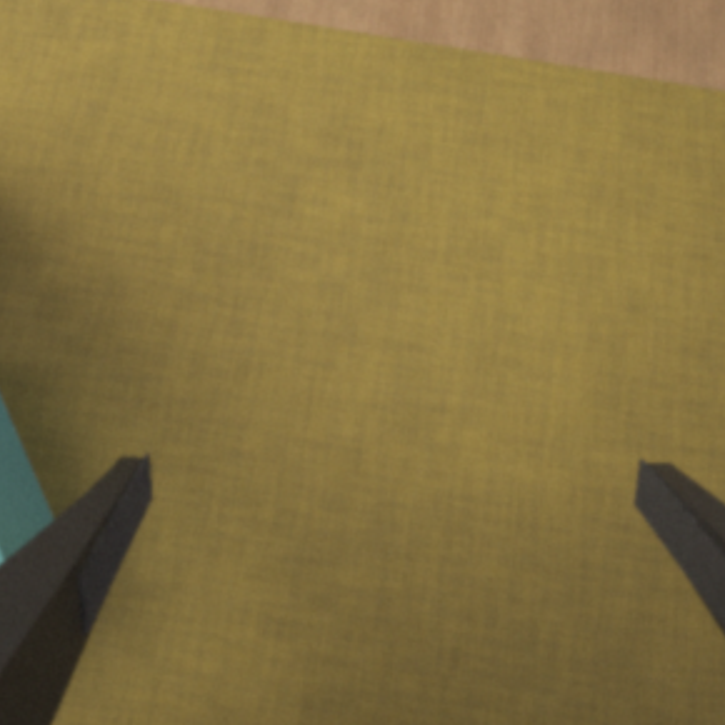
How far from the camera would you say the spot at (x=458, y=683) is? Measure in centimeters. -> Approx. 14.3 cm.
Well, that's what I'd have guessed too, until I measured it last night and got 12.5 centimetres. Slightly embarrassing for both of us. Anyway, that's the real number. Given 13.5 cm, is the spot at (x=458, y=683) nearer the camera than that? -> Yes.
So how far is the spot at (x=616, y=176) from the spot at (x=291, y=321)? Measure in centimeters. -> Approx. 7.5 cm.
